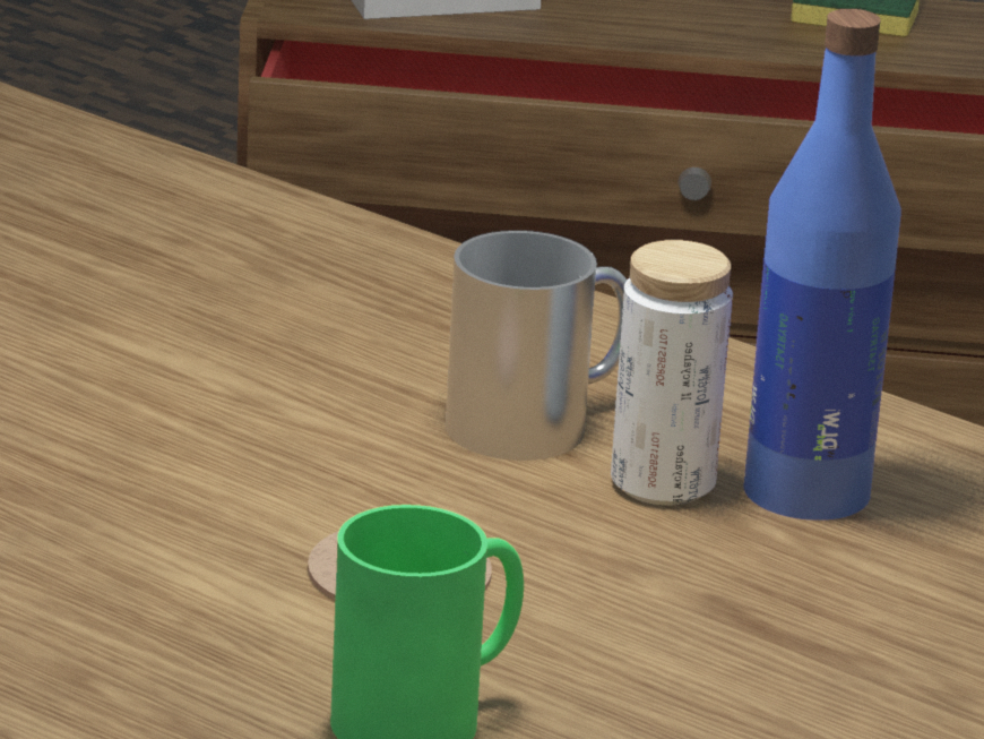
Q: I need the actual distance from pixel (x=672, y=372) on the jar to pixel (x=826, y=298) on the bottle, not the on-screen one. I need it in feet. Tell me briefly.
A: roughly 0.3 ft
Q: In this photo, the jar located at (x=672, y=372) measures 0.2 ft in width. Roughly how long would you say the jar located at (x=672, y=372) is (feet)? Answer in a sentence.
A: It's 0.5 ft long.
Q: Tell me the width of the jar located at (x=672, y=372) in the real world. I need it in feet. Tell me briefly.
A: 0.2 ft
